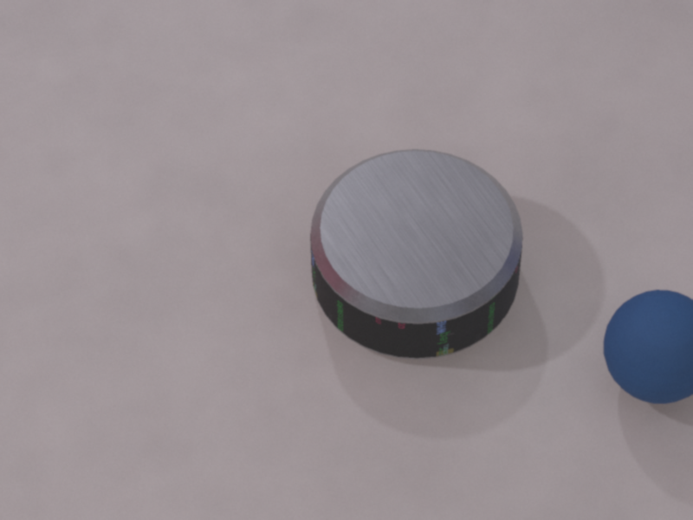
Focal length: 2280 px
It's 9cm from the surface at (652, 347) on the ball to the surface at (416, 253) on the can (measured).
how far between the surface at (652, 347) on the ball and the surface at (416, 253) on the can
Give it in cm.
As the crow flies, the surface at (652, 347) on the ball to the surface at (416, 253) on the can is 9 centimeters.
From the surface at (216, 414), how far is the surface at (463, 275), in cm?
As the crow flies, the surface at (216, 414) to the surface at (463, 275) is 9.9 centimeters.
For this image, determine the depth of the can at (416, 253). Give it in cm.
In camera coordinates, the can at (416, 253) has a depth of 80.1 centimeters.
